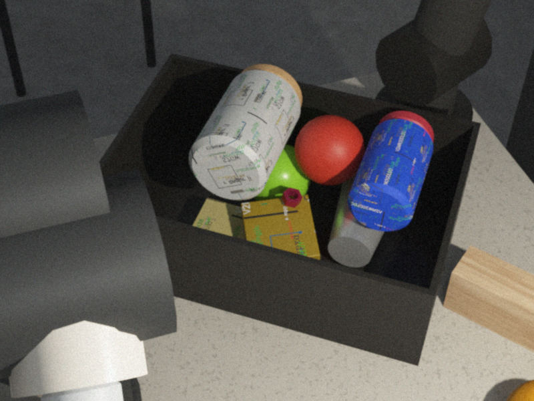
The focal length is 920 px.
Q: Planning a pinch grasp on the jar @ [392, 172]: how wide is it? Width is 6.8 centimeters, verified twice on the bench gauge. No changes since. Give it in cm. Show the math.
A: Real size ≈ 6.8 cm (your figure)
So the width is 6.8 cm.
